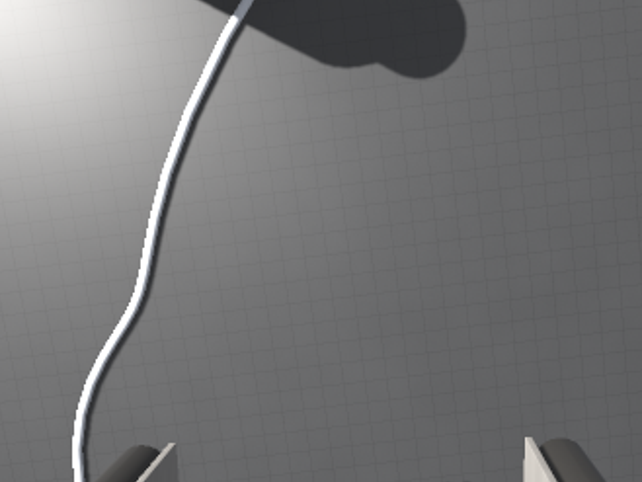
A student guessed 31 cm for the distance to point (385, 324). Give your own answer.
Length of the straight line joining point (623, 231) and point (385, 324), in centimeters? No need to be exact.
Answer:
~9 cm
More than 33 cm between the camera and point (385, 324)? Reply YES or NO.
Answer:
NO
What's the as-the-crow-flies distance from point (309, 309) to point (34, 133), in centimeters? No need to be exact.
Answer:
~12 cm
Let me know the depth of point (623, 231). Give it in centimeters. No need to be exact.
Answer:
~24 cm
